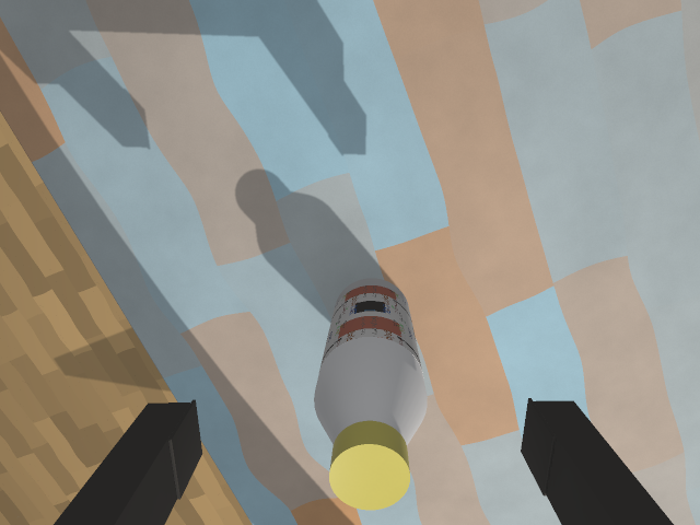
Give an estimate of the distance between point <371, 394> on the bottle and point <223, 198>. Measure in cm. 17.2
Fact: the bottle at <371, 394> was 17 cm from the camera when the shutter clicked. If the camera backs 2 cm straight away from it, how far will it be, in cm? 19
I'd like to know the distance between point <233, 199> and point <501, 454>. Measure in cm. 27.4
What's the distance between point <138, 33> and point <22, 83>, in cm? 8
